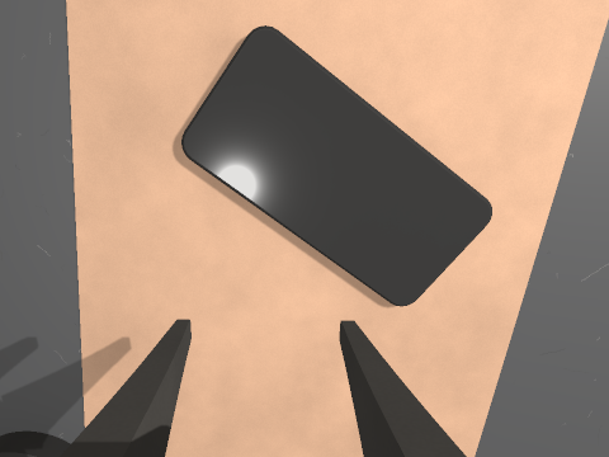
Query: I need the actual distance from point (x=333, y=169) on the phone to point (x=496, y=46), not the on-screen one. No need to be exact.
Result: Approximately 10 cm.
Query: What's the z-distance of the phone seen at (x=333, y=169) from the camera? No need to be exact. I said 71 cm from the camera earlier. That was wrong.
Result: Approximately 22 cm.
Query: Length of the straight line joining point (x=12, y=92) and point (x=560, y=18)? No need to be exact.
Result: Approximately 28 cm.
